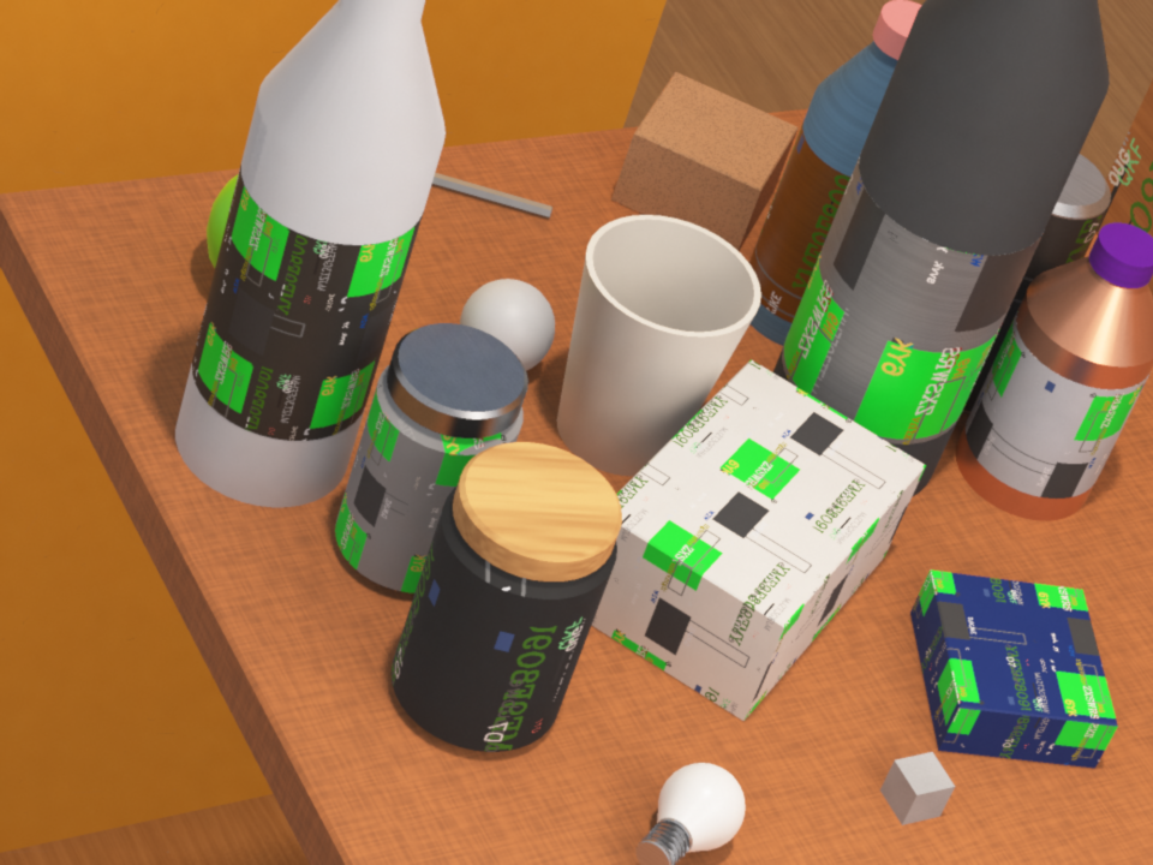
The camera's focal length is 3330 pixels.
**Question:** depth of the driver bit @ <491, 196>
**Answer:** It's about 162 cm away.

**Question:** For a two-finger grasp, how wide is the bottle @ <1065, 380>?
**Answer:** Looks like 7 cm.

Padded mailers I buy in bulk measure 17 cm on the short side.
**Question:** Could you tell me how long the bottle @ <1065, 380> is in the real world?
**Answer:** close to 15 cm

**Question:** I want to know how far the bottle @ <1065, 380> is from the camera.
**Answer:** Close to 151 cm.

